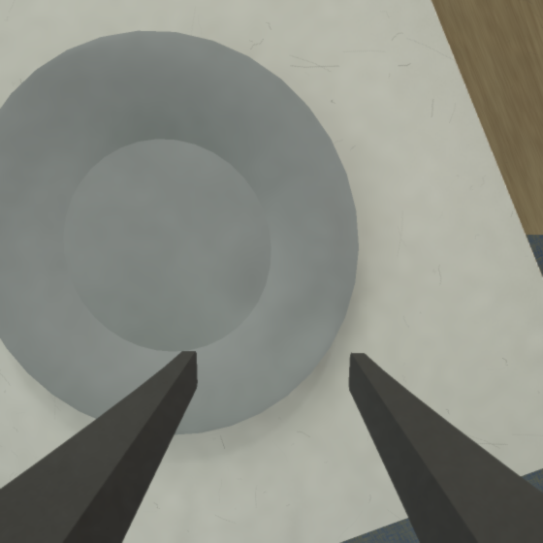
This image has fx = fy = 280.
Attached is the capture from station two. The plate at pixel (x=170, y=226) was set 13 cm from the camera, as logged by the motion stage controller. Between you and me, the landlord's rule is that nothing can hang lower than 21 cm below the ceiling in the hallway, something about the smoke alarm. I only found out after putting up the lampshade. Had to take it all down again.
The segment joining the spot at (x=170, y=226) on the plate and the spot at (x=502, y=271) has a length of 15 cm.
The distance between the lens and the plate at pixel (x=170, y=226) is 13 cm.
